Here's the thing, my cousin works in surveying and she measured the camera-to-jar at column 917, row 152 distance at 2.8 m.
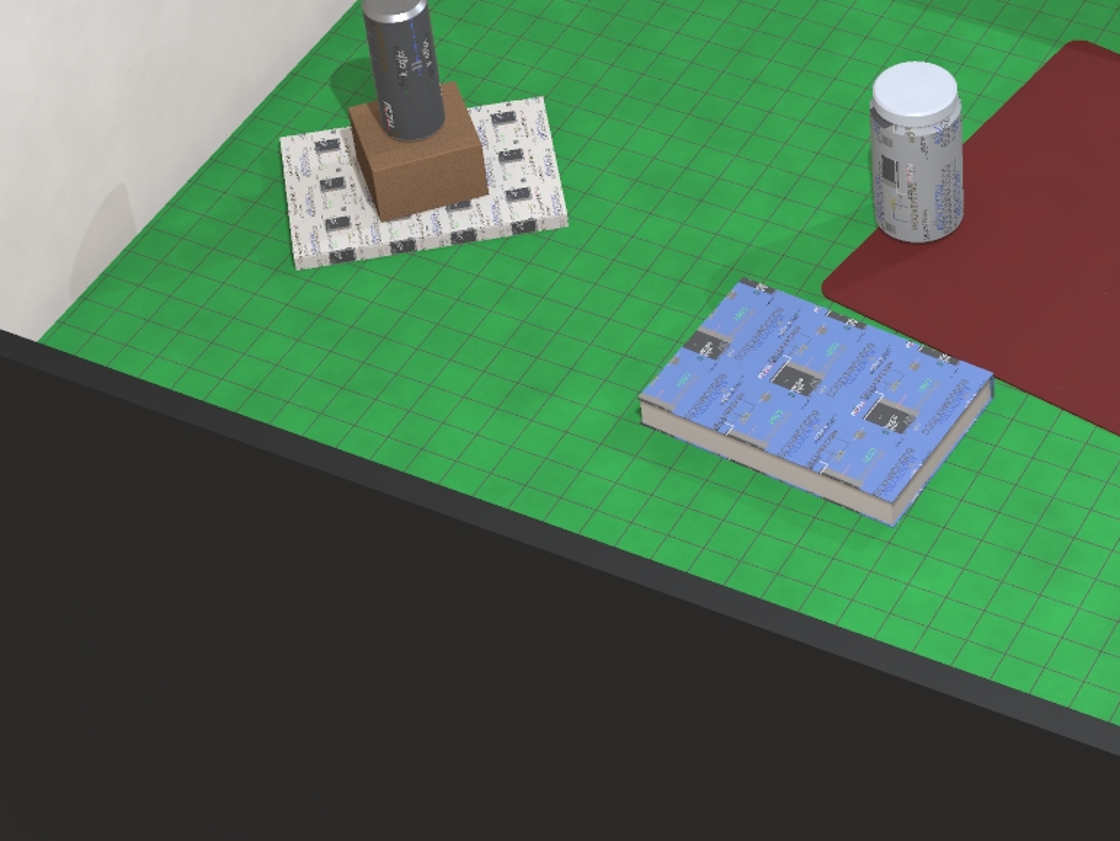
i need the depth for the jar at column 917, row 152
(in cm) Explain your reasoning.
Distance from the camera = 280.0 cm (from the question)
So the depth is 280.0 cm.
